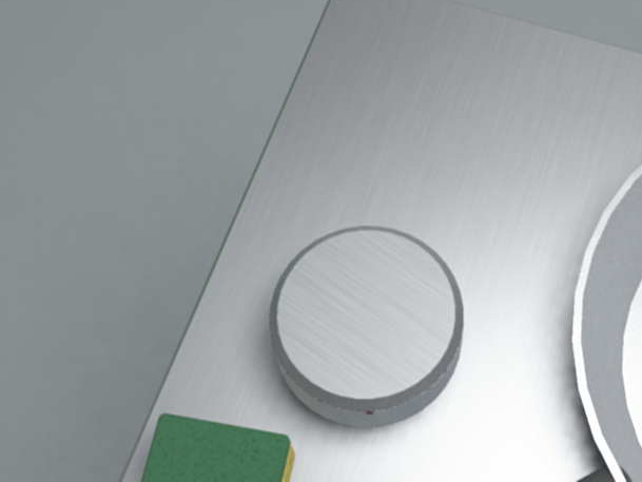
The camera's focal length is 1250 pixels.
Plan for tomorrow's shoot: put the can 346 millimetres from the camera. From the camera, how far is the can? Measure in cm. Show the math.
True size ≈ 8.4 cm
Edge pixels: (269, 326), (463, 326)
Apparent size = 463 - 269 = 194 px
Depth = focal length · true size / apparent size = 1250 · 8.4 / 194 = 54.1 cm
